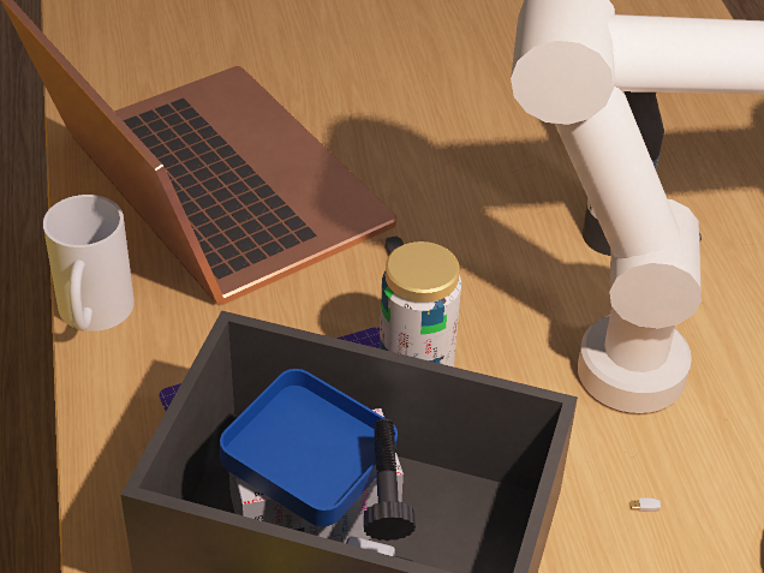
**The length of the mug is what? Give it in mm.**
My estimate is 123 mm.

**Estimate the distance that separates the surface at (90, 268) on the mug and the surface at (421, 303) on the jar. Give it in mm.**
approx 303 mm

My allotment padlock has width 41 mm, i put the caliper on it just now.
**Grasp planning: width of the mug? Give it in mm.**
Just about 69 mm.

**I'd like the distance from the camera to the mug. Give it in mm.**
Maybe 1306 mm.

